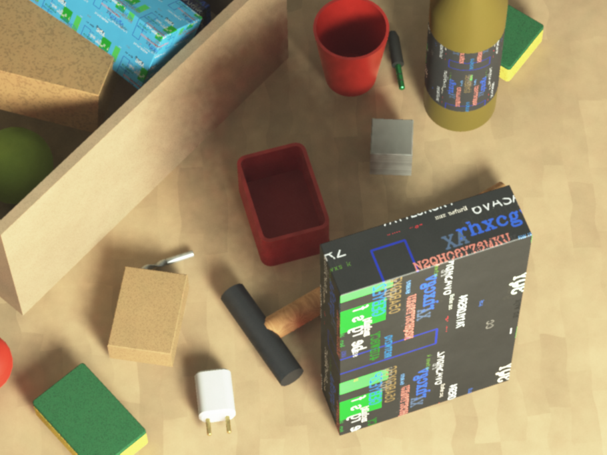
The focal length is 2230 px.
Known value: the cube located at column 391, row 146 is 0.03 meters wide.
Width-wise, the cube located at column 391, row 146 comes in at 0.03 meters.
